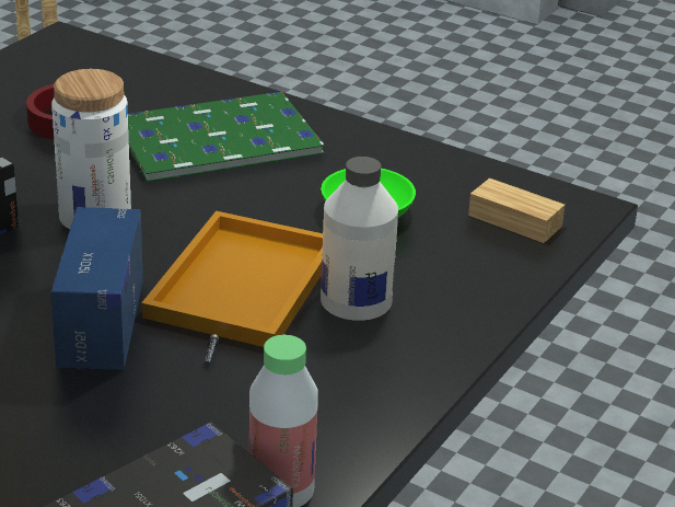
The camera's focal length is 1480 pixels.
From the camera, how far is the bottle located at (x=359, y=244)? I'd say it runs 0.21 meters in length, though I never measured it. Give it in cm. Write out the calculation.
Actual size ~ 14.7 cm
Opposite edges: (355, 320), (364, 157)
Apparent size = sqrt((364 - 355)**2 + (320 - 157)**2) = 163 px
Distance = focal length * actual size / apparent size = 1480 * 14.7 / 163 = 133.5 cm
